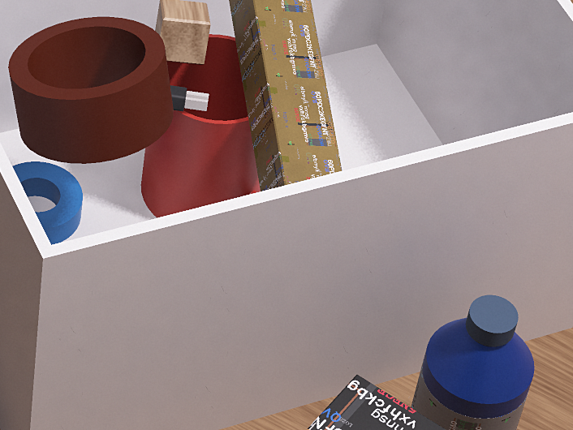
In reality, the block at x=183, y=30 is 0.04 meters wide.
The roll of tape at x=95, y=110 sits 1.5 meters from the camera.
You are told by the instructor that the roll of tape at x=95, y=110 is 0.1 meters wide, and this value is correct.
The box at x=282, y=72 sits 1.59 meters from the camera.
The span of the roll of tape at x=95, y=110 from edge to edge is 0.1 meters.
